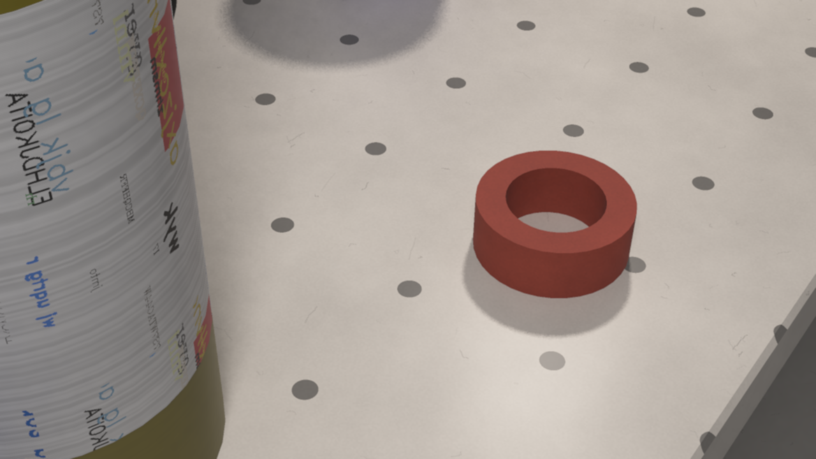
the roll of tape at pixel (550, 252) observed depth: 36.6 cm
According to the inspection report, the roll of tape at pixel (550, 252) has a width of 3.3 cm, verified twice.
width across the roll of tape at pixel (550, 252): 3.3 cm
